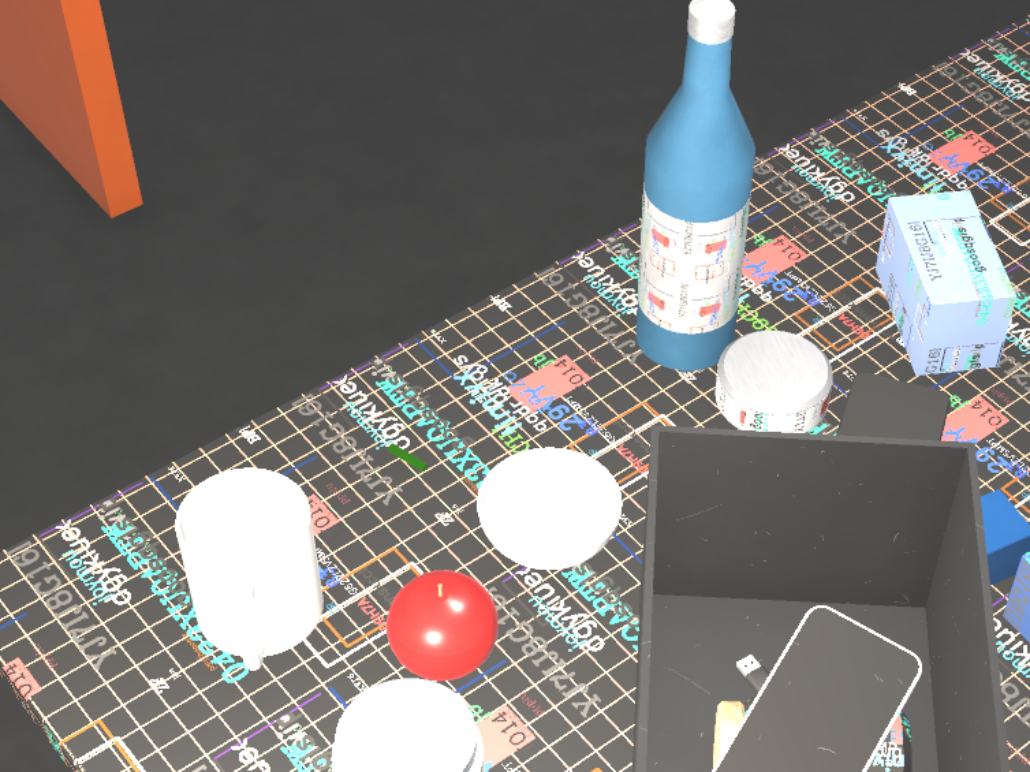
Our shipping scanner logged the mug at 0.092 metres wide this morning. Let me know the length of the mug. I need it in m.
0.142 metres.
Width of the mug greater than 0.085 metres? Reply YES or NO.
YES
